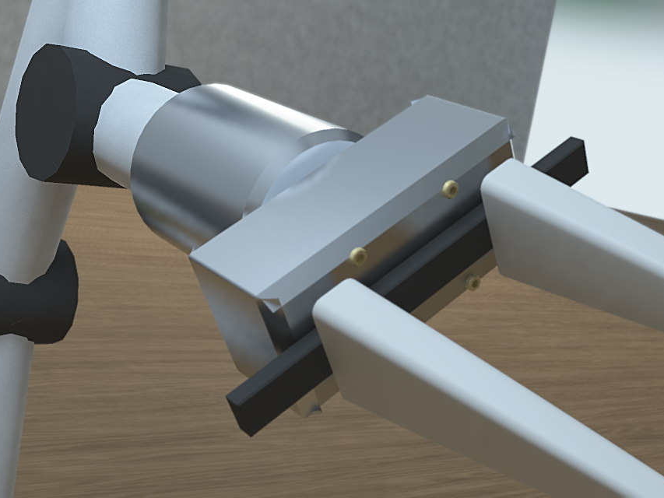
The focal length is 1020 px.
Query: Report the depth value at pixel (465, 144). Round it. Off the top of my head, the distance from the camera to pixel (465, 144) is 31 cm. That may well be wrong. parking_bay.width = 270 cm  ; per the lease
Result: about 28 cm
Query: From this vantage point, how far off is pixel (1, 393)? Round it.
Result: about 48 cm
